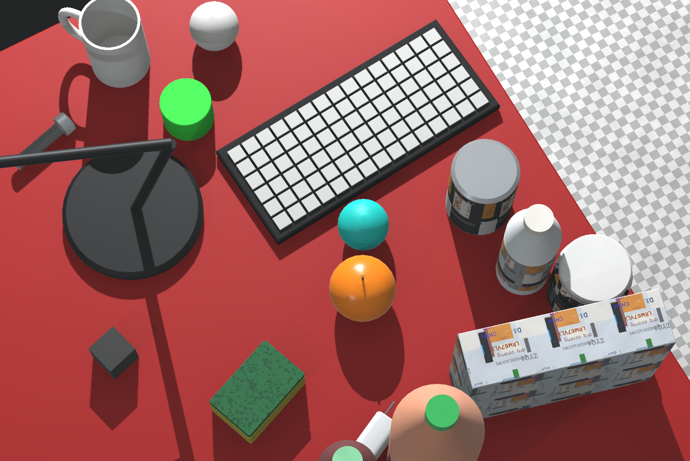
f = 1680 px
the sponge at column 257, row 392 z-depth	1.8m
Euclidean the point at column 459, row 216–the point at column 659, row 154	1m
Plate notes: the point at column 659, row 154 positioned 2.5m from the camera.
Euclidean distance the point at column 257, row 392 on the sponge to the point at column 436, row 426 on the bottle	0.3m
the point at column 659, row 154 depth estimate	2.5m
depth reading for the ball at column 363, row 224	1.7m
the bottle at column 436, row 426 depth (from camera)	1.4m
